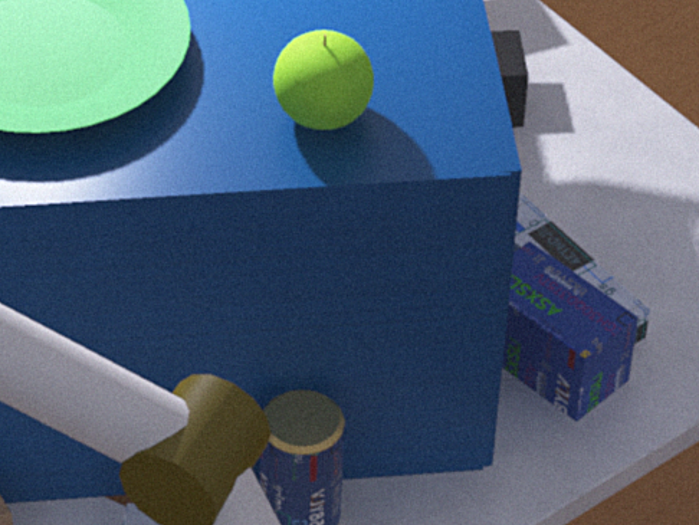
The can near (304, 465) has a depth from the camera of 2.21 meters.
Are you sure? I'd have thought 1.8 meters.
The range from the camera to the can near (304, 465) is 2.21 meters.
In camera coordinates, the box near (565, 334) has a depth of 2.34 meters.
